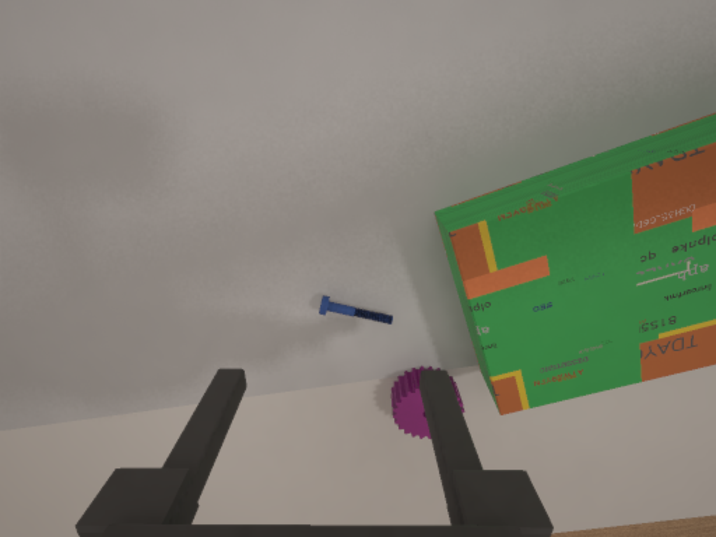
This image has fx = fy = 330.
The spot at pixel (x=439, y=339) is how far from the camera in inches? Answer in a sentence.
The depth of the spot at pixel (x=439, y=339) is 8.3 inches.
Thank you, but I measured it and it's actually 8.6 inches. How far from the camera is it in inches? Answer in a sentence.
The spot at pixel (x=439, y=339) is at a depth of 8.6 inches.
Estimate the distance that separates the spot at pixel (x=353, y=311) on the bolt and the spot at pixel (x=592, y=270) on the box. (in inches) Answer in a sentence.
The direct distance between the spot at pixel (x=353, y=311) on the bolt and the spot at pixel (x=592, y=270) on the box works out to 4.9 inches.
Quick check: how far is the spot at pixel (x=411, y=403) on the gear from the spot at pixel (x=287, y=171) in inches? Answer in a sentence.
Going straight from the spot at pixel (x=411, y=403) on the gear to the spot at pixel (x=287, y=171) covers 6.4 inches.
